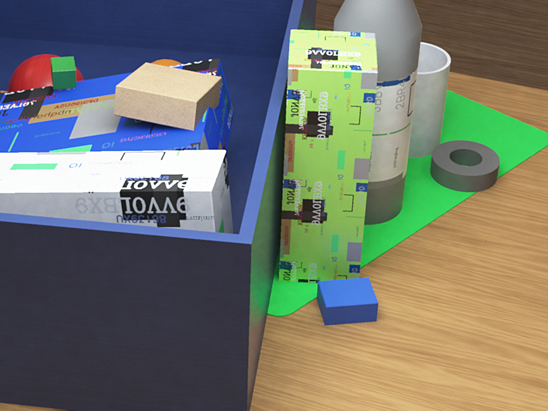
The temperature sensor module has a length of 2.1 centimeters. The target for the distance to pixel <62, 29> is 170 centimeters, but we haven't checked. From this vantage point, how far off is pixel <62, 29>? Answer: 140.7 centimeters
